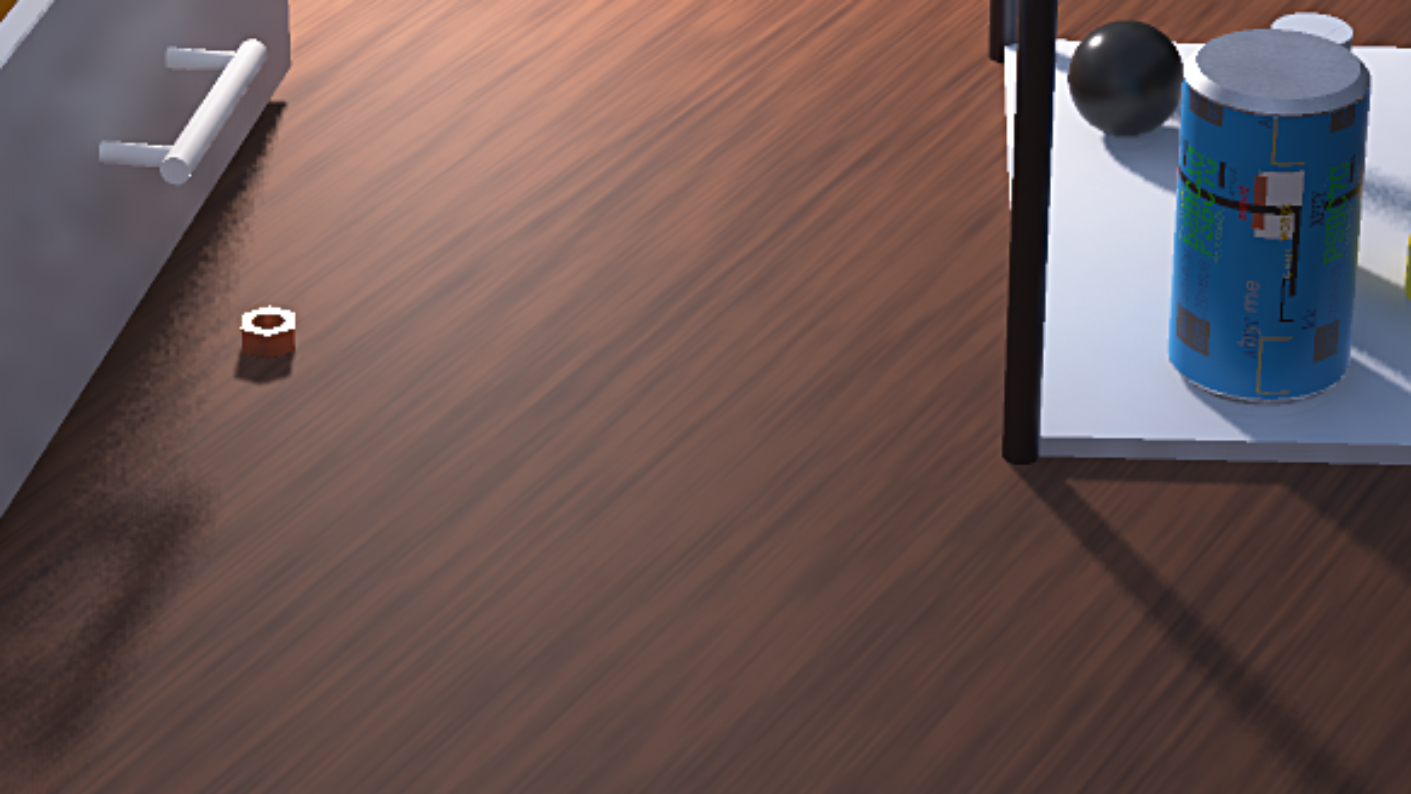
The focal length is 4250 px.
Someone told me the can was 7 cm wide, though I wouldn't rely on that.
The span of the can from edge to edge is 6 cm.
